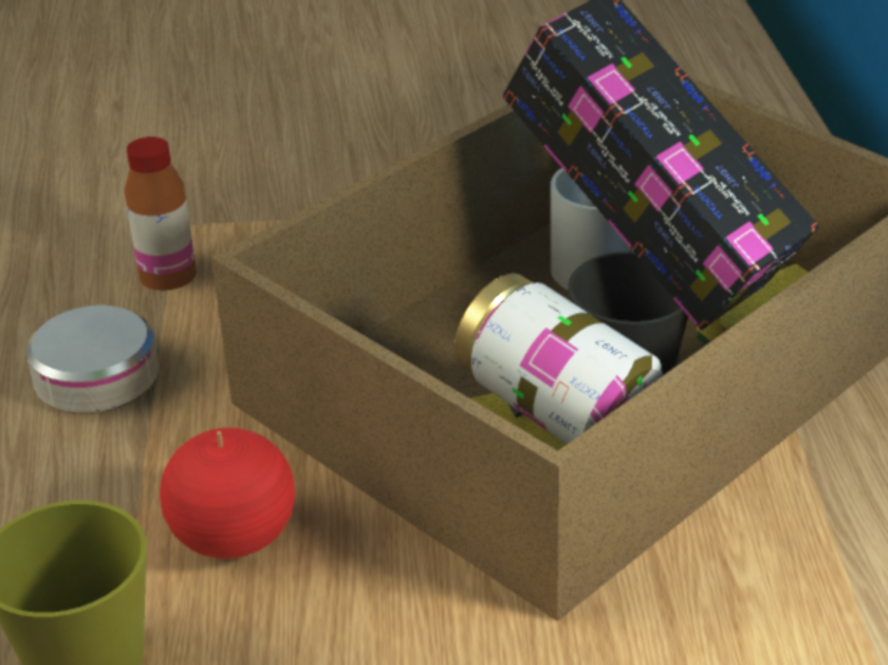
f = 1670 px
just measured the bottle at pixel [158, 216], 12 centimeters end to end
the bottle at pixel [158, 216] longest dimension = 12 centimeters
